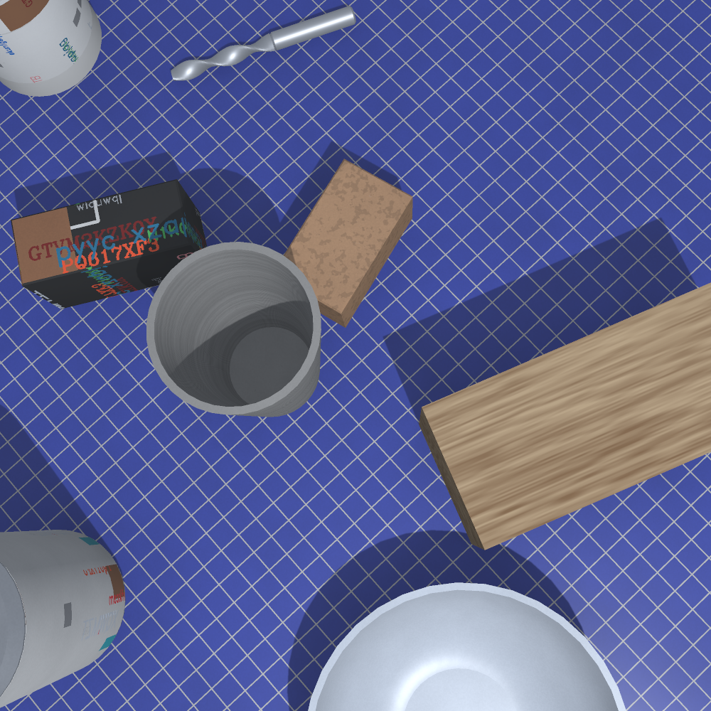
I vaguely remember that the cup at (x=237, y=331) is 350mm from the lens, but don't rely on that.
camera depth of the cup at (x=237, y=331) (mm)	429
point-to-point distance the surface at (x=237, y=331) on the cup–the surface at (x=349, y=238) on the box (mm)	69
